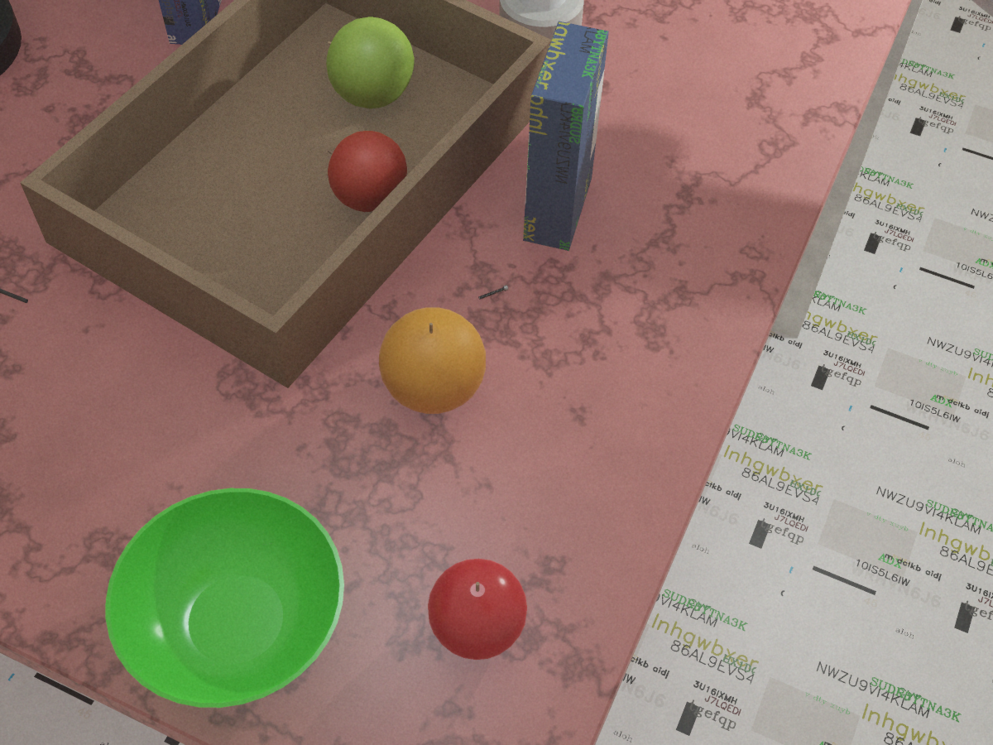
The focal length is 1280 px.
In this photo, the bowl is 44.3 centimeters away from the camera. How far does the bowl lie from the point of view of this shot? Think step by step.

Depth = 44.3 cm (from the question)
So the depth is 44.3 cm.
